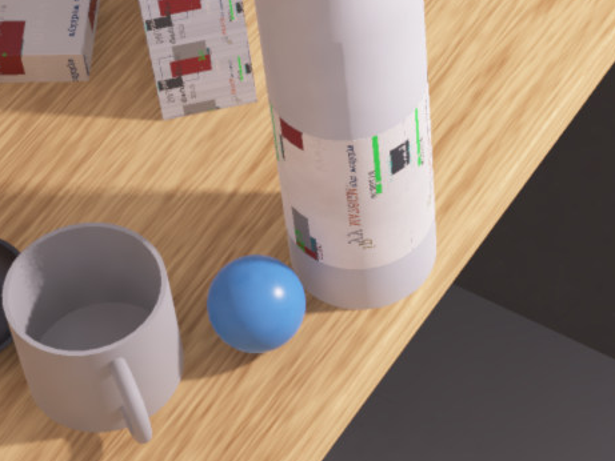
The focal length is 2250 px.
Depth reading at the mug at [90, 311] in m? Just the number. 1.33
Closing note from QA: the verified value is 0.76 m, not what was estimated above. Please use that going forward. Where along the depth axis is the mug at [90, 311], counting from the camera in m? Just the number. 0.76
